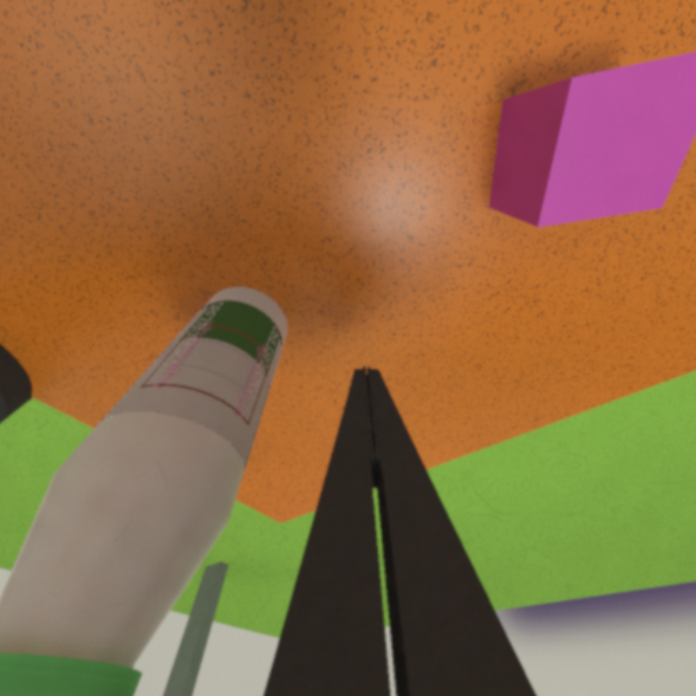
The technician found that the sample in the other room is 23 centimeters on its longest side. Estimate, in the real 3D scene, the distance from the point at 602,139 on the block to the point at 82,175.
About 18 centimeters.

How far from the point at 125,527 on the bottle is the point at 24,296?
About 16.1 centimeters.

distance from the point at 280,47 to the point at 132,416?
About 12.2 centimeters.

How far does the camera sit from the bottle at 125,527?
About 5.6 centimeters.

